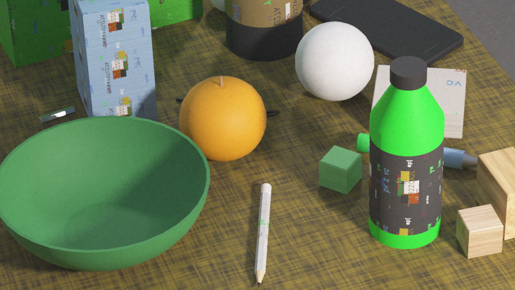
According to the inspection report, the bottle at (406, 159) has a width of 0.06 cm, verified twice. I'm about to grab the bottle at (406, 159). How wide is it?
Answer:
I think there's been a mix-up: it looks like 0.06 m, not 0.06 cm.
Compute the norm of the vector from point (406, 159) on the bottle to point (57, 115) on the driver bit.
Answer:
About 0.38 m
